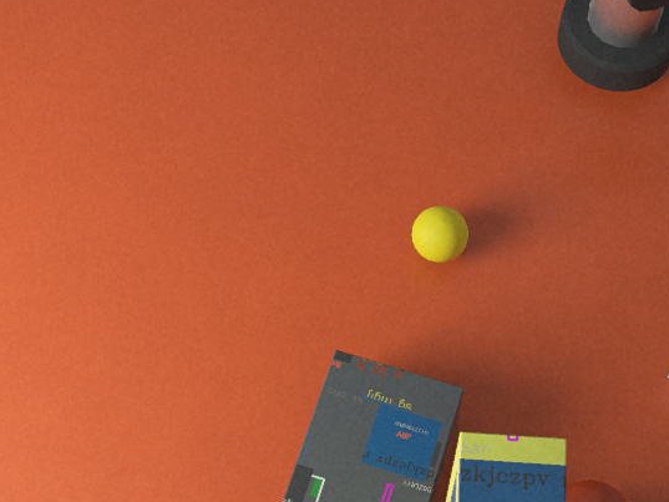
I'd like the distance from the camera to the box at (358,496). approximately 37.1 inches
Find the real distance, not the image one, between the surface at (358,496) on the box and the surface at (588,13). approximately 16.4 inches
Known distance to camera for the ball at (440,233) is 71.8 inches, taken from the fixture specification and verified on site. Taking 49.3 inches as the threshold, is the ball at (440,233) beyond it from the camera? yep
